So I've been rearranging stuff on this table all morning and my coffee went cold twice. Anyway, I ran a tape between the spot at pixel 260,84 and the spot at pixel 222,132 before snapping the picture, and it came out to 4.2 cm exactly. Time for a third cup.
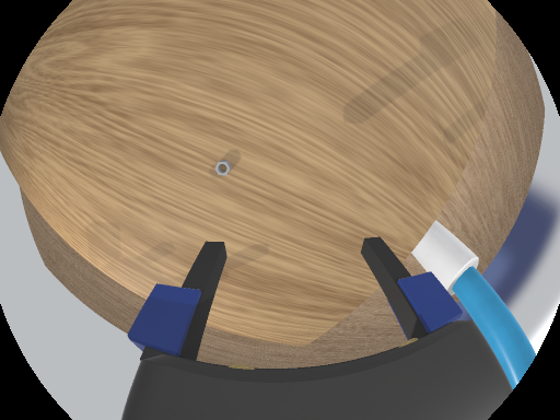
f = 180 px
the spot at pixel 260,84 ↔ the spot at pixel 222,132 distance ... 4.2 cm
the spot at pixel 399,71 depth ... 9.2 cm
